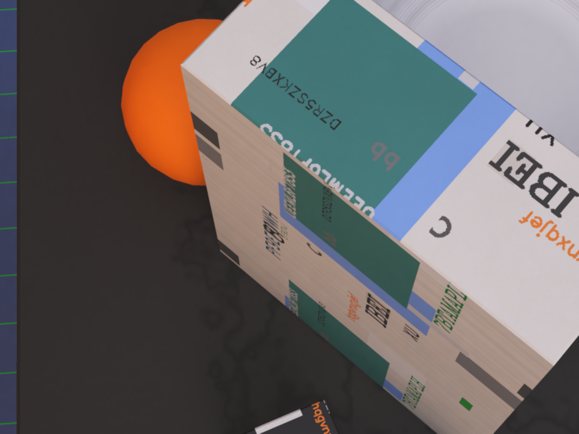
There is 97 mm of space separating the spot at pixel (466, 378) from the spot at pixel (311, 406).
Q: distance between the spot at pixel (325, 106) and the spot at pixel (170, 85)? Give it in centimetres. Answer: 16.5 cm.
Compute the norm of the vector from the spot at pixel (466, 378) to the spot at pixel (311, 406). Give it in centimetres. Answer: 9.7 cm.
